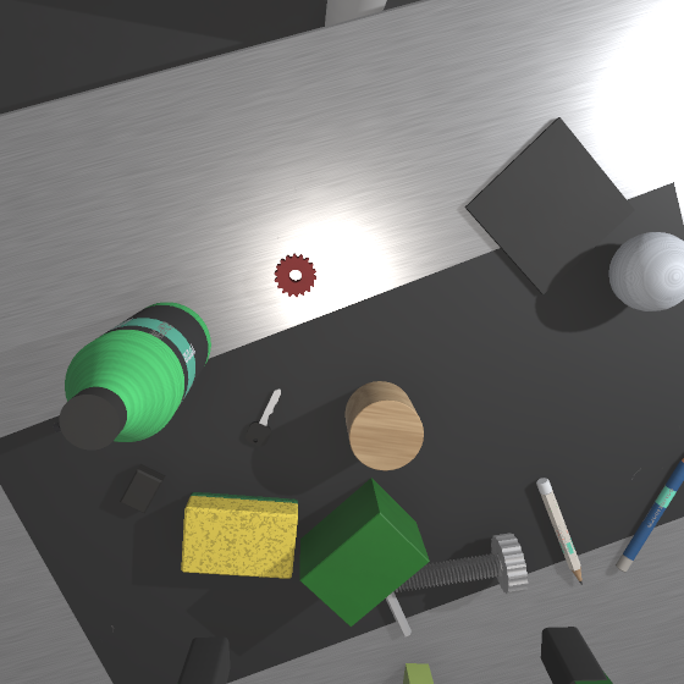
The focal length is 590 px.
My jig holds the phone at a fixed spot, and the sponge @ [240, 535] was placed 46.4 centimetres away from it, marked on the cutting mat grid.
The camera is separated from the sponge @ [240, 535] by 46.4 centimetres.
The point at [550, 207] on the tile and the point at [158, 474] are 37 centimetres apart.
